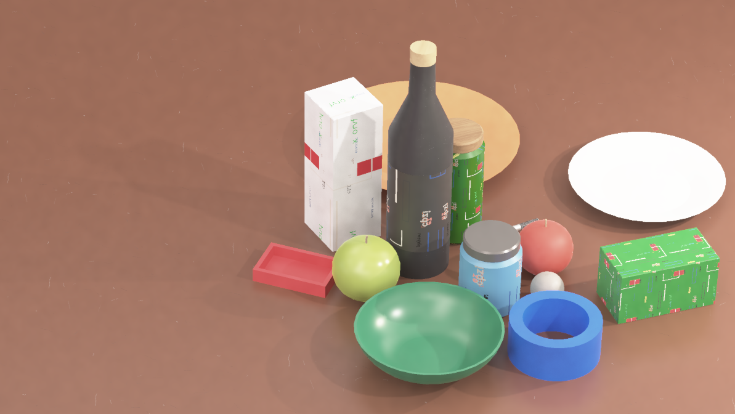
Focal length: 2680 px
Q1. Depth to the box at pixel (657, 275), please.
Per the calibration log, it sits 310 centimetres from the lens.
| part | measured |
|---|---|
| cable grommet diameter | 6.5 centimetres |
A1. 310 centimetres.

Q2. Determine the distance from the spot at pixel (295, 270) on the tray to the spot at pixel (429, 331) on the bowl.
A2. ~20 centimetres.

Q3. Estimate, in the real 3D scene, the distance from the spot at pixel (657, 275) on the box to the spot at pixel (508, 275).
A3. ~17 centimetres.

